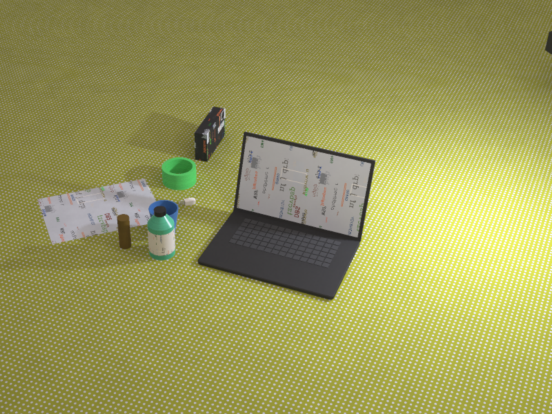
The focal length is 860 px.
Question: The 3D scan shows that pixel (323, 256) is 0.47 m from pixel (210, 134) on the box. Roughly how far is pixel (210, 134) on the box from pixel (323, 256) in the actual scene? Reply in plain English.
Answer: It comes to 0.47 m.

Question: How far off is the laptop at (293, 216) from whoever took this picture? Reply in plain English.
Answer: The depth is 1.87 m.

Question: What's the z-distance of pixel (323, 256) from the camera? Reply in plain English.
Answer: Depth: 1.79 m.

